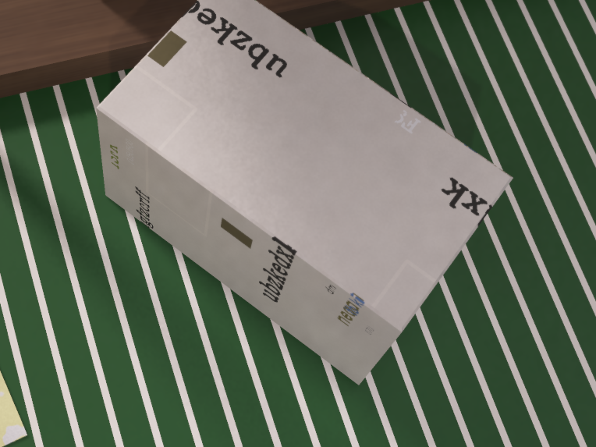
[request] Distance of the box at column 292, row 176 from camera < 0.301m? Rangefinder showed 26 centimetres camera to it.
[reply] yes
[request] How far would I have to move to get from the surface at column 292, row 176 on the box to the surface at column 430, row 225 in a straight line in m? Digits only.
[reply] 0.035
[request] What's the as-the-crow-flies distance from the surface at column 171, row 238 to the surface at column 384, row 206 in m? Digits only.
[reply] 0.073
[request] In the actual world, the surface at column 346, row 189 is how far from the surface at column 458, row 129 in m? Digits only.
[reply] 0.087
